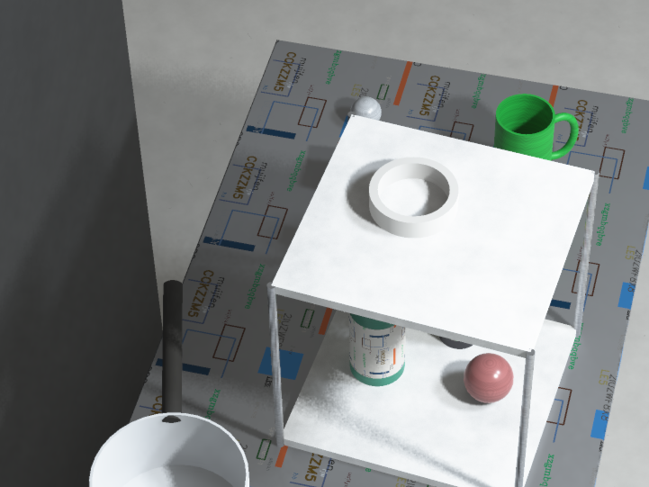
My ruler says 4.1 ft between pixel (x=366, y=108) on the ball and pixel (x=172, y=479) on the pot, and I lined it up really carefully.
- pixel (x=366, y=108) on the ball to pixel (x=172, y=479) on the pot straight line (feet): 4.1
